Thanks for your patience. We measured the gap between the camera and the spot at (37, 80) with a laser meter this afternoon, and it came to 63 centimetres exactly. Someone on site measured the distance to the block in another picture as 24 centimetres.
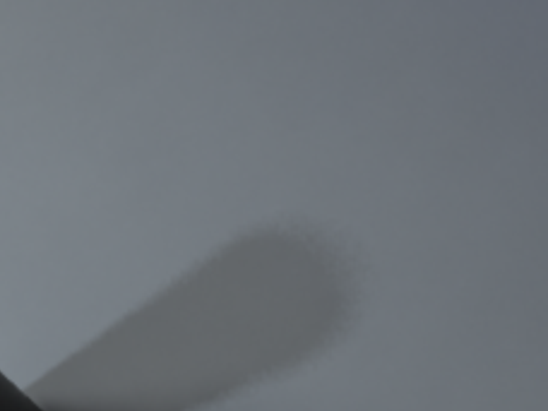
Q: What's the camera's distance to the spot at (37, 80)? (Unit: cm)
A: The range from the camera to the spot at (37, 80) is 63 centimetres.
